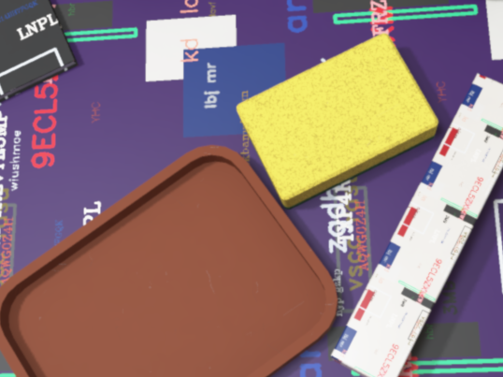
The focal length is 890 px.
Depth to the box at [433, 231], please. Close to 542mm.
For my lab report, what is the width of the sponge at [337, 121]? About 76mm across.
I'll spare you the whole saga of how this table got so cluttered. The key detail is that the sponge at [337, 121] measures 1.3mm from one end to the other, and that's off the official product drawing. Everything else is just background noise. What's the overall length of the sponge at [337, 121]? 1.3mm can't be right. It looks like about 113mm.
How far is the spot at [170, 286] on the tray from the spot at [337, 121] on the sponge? I'd say 154mm.
